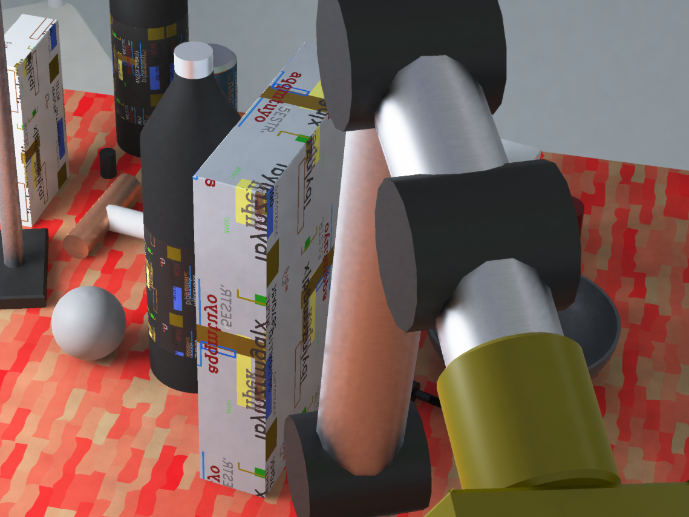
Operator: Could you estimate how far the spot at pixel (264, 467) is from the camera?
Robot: 144.3 cm
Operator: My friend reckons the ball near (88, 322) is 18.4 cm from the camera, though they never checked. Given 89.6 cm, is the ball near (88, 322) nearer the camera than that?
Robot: no
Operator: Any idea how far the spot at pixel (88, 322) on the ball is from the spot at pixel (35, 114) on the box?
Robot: 25.1 cm
